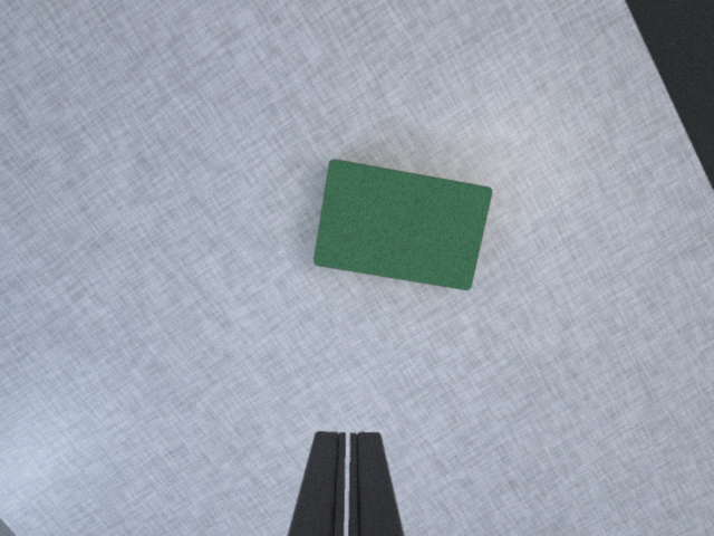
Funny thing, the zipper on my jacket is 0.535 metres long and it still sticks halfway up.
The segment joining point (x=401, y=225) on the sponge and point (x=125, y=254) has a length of 0.194 metres.
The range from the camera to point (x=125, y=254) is 0.331 metres.
